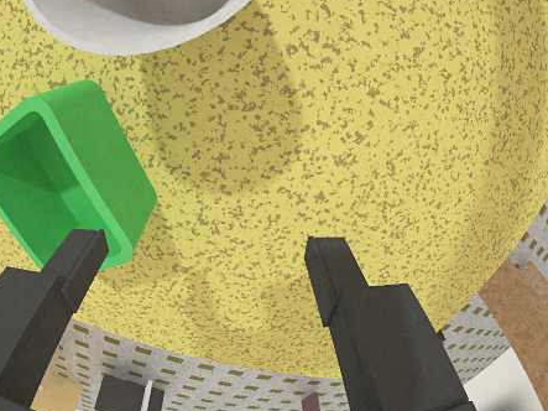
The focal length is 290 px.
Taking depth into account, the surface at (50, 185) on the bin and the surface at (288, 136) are 17.9 cm apart.
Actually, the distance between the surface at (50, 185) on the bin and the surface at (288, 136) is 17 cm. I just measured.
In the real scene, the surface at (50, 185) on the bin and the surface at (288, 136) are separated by 17 cm, point to point.
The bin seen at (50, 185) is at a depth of 16.1 cm.
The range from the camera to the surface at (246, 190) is 18.9 cm.
